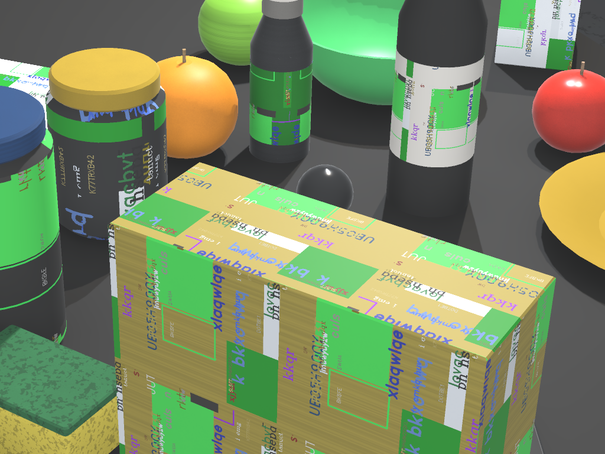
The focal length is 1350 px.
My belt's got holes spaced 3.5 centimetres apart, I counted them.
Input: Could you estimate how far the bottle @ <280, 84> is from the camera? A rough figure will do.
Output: approximately 98 centimetres
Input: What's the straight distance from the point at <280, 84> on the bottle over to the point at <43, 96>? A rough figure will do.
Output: approximately 19 centimetres
